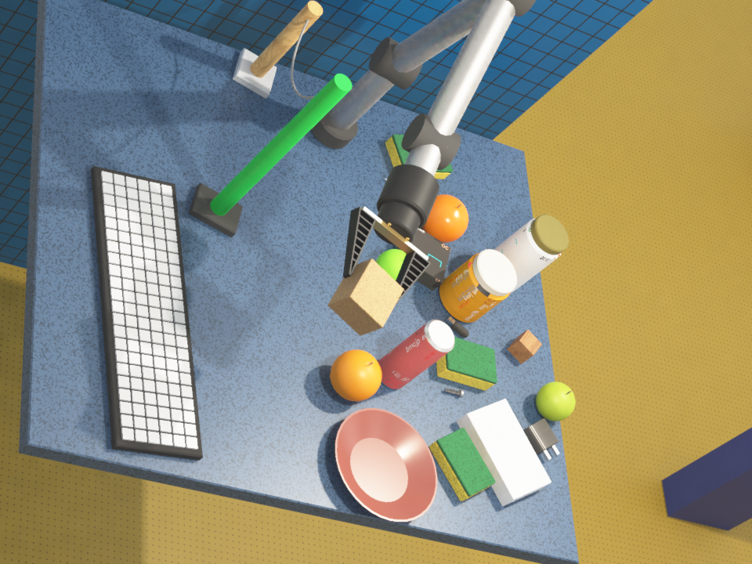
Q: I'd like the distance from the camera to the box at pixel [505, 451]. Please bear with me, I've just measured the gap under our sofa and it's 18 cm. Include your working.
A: Real span ≈ 14.7 cm
Edges: (480, 408), (527, 494)
Apparent span = √((527 - 480)² + (494 - 408)²) = 98 px
Focal length ≈ 1800 px
Depth = focal length · real span / apparent span = 1800 · 14.7 / 98 = 270.0 cm
